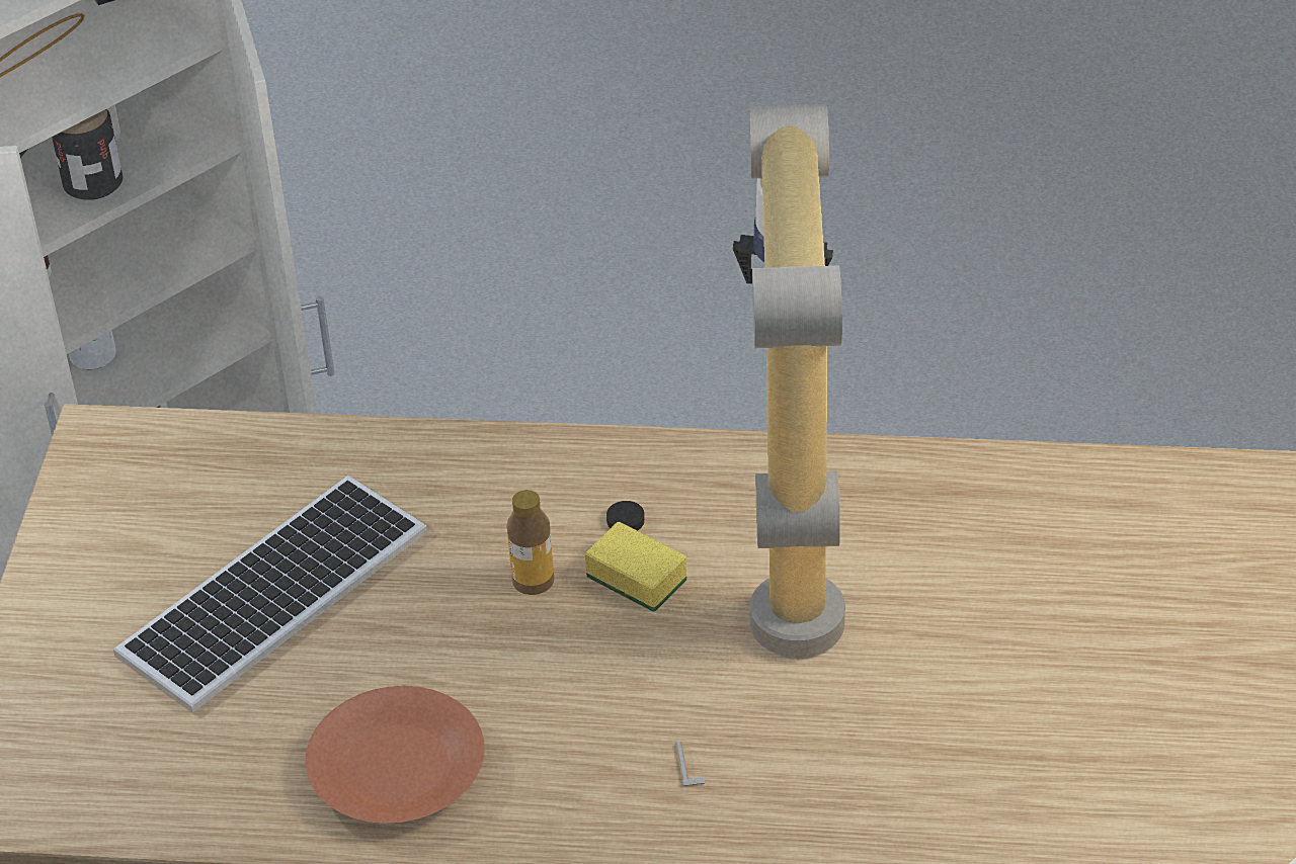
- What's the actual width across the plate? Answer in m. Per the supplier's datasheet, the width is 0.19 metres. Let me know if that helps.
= 0.19
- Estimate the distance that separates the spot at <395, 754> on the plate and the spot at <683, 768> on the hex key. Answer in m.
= 0.31
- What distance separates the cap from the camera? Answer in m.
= 3.33
